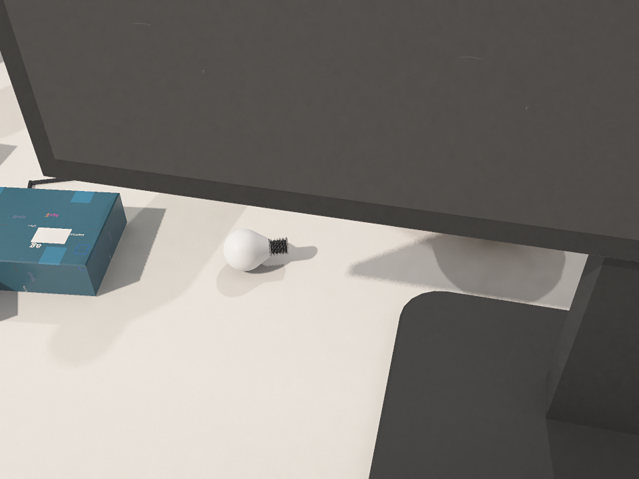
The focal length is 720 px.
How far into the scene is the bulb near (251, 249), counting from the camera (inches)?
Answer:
17
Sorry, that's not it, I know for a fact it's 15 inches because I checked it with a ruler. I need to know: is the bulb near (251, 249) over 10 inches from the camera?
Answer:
Yes
